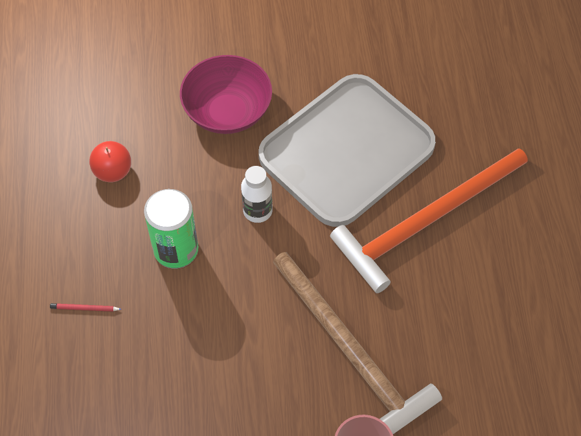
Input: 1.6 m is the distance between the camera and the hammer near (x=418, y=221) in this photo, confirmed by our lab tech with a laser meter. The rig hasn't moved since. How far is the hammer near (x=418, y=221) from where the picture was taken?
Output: Using the given value, 1.6 m.
